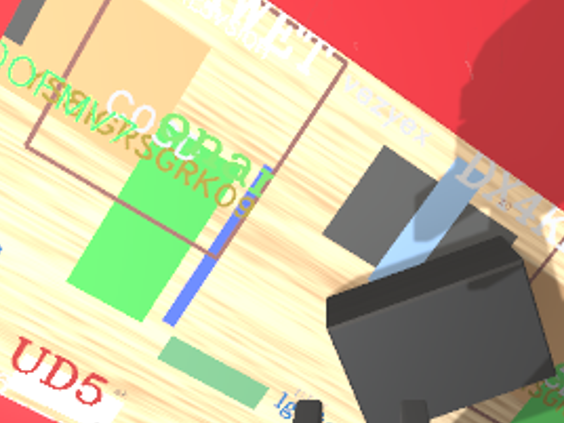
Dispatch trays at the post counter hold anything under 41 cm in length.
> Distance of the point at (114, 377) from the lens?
about 27.4 cm
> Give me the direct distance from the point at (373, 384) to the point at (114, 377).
about 12.5 cm
